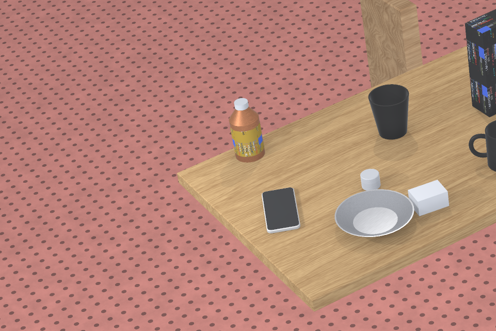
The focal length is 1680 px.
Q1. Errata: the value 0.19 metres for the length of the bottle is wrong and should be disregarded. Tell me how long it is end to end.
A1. Approx. 0.15 metres

